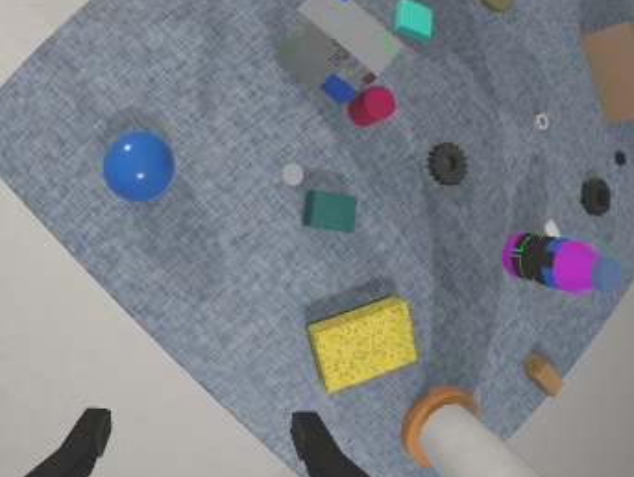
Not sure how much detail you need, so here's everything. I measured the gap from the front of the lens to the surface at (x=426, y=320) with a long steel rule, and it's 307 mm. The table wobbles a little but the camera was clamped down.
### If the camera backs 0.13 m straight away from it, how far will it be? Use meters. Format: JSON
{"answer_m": 0.437}

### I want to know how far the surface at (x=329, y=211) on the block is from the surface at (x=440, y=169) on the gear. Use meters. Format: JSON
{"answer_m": 0.094}

